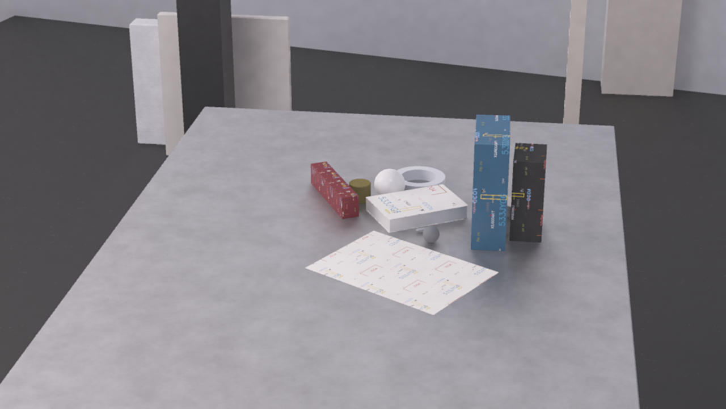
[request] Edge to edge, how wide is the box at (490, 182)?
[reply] About 7cm
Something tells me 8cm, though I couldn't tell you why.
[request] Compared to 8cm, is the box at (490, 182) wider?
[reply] No
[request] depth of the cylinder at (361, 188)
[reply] About 275cm
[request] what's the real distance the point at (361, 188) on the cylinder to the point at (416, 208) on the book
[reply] About 14cm
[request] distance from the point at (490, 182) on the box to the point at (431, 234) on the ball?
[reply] About 16cm
